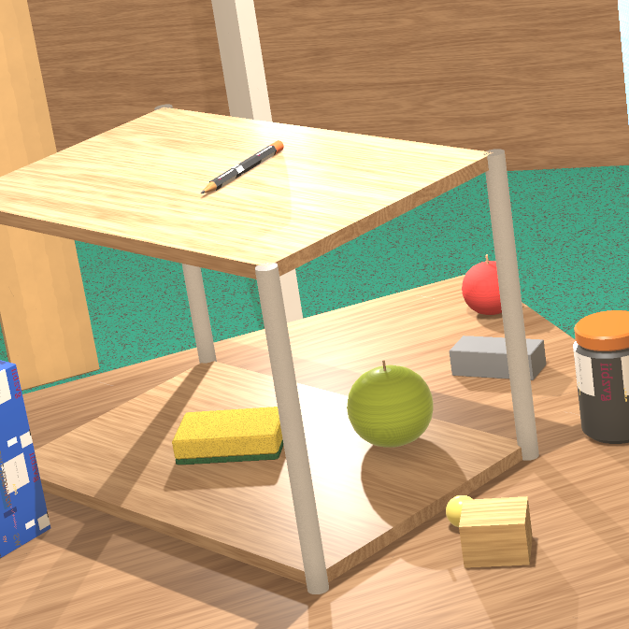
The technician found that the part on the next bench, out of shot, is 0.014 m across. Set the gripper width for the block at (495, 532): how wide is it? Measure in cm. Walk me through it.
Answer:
Distance ≈ 183.5 cm
Edges: (460, 534), (531, 530)
Size in the image = √((531 − 460)² + (534 − 530)²) = 71 px
Focal length ≈ 2150 px
True size = distance × size in the image / focal length = 183.5 × 71 / 2150 = 6.1 cm
